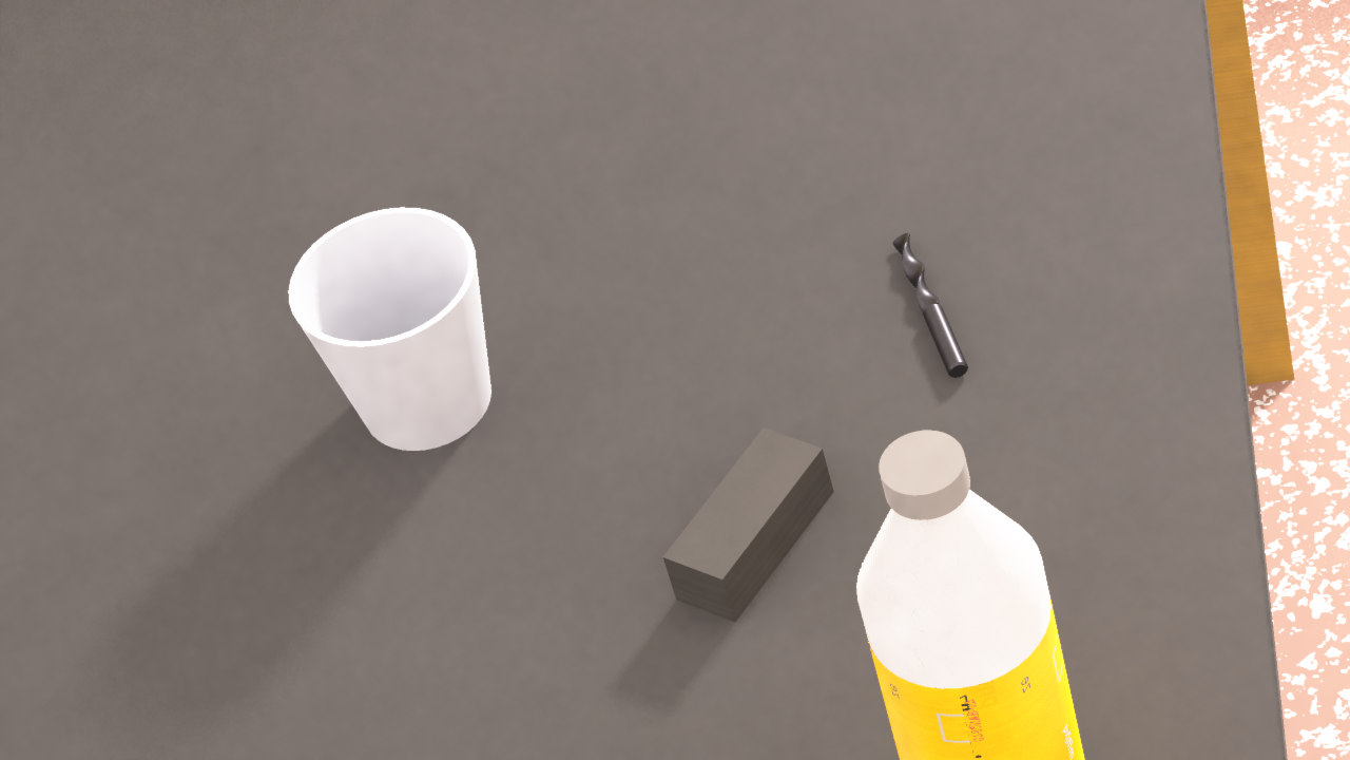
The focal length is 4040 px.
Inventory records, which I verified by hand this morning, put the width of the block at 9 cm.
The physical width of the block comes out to 9 cm.
